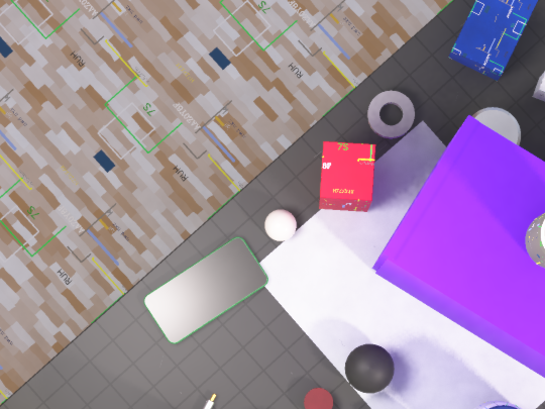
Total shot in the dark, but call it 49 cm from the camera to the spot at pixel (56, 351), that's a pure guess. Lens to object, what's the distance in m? 3.75 metres.
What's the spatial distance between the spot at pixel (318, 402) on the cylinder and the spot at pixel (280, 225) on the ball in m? 0.24 metres.
